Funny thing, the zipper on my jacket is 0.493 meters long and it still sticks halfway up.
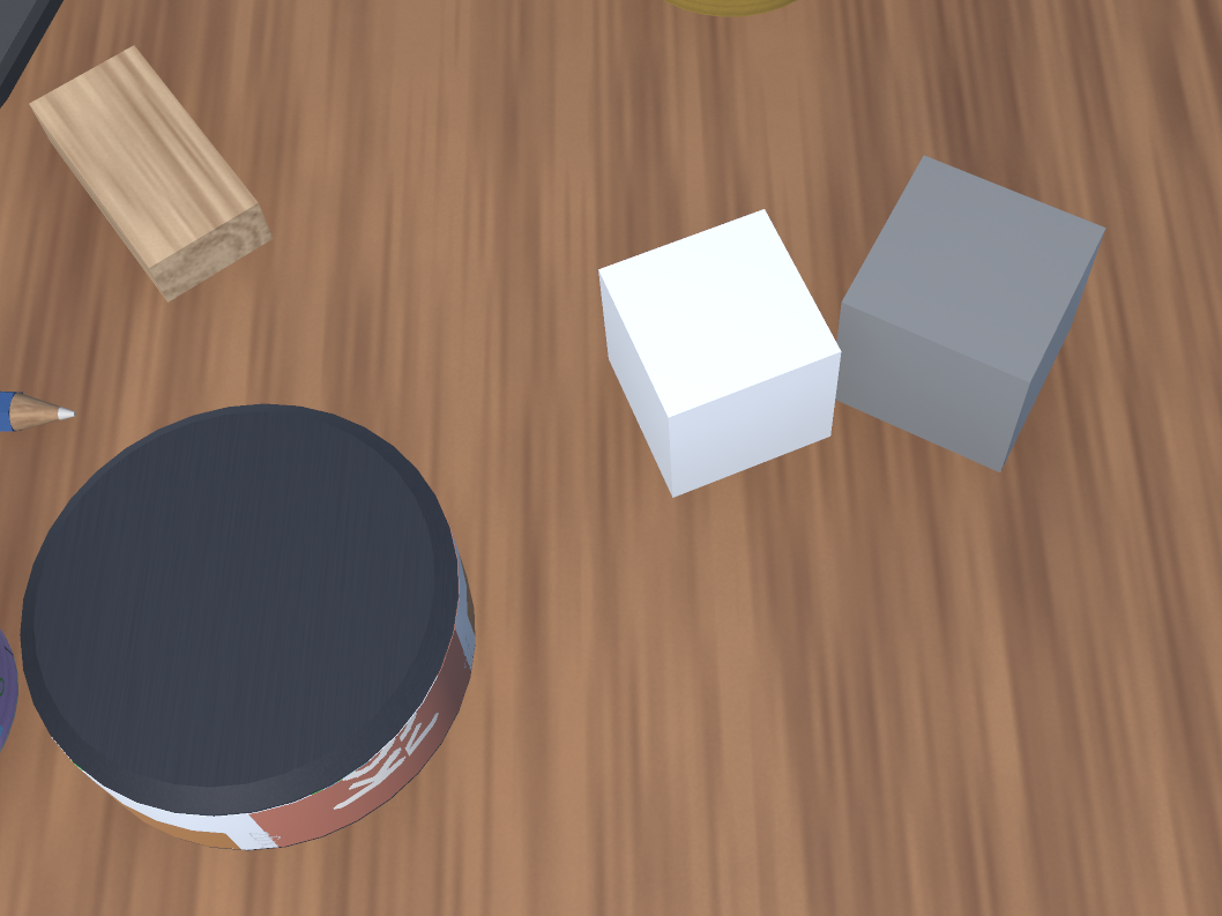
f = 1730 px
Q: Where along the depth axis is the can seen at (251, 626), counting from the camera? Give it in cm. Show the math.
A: Real span ≈ 8.7 cm
Opposite edges: (93, 473), (414, 774)
Span in the image = sqrt((414 - 93)^2 + (774 - 473)^2) = 440 px
Depth = focal length * real span / span in the image = 1730 * 8.7 / 440 = 34.2 cm
